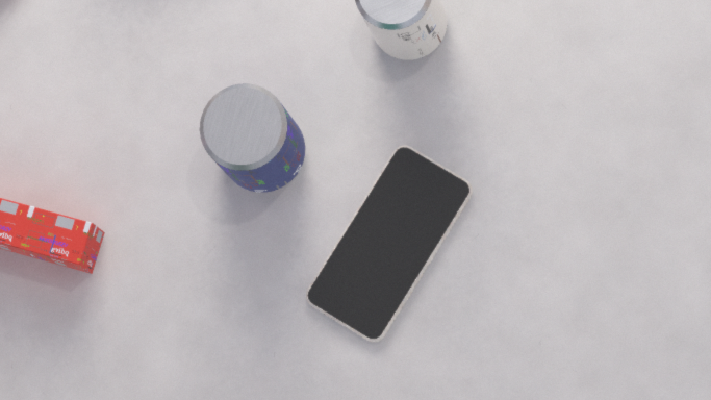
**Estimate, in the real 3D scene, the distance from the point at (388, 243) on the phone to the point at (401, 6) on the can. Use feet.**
About 0.7 feet.

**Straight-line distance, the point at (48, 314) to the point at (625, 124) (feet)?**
About 1.7 feet.

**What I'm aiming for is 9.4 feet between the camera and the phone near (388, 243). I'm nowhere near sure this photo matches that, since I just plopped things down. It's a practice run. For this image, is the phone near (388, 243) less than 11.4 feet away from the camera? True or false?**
True.

